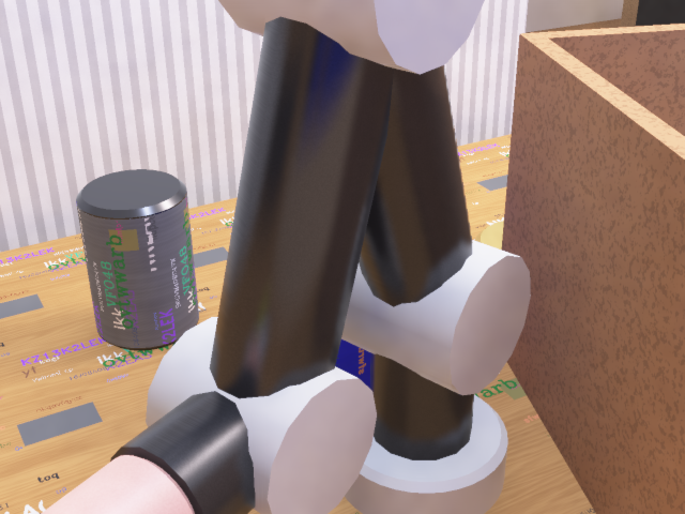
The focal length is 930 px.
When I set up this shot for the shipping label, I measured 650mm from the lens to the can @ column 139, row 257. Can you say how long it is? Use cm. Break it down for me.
Depth = 65.0 cm (as stated)
Endpoints: (128, 171), (148, 350)
Apparent size = √((148 − 128)² + (350 − 171)²) = 180 px
True size = depth × apparent size ÷ focal length = 65.0 × 180 ÷ 930 = 12.6 cm
